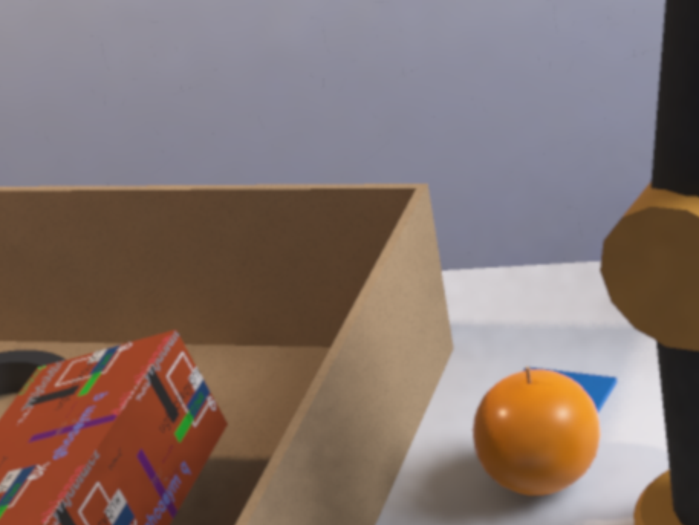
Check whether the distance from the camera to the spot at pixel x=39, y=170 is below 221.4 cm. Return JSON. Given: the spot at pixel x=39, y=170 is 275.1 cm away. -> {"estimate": false}
